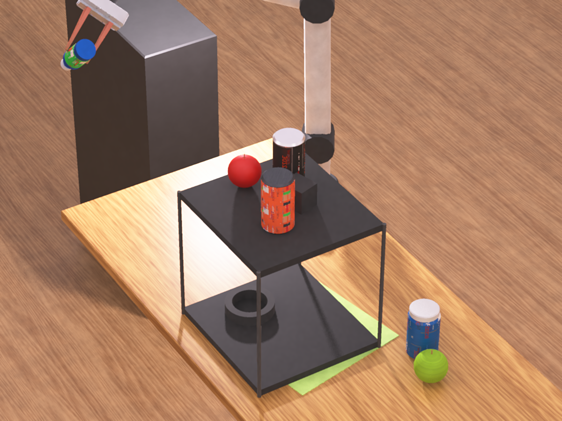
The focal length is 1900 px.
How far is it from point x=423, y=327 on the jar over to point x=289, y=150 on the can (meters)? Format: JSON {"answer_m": 0.46}
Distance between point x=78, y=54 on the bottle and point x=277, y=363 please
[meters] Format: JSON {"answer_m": 0.82}
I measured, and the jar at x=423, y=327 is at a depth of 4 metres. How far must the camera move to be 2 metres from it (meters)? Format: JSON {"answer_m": 2}
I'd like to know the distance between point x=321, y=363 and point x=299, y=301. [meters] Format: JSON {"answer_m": 0.21}
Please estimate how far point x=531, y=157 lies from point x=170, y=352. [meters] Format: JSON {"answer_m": 1.52}
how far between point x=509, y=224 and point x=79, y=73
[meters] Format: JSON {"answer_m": 1.46}
